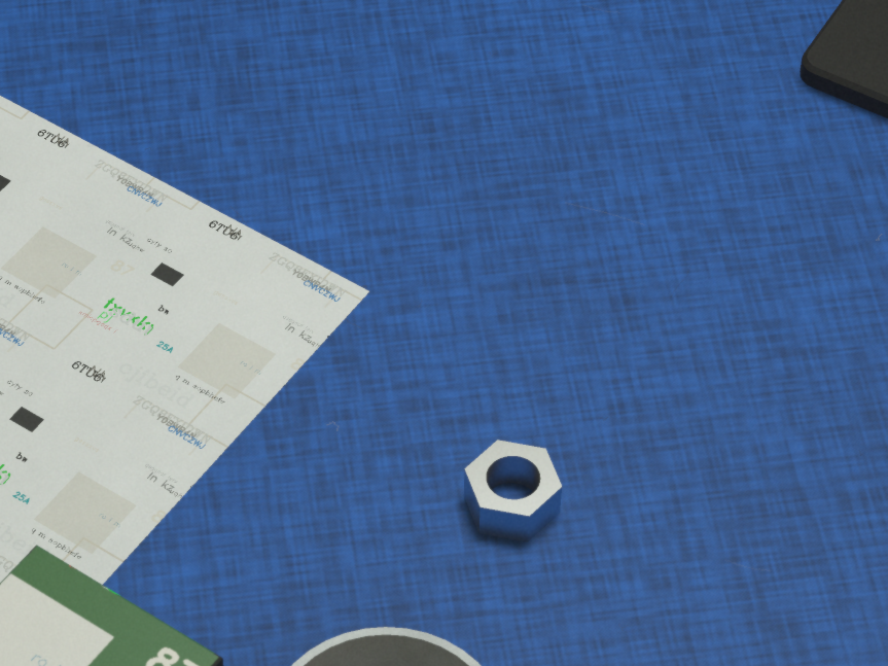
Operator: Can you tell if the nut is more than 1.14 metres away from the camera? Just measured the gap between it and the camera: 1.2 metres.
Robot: Yep
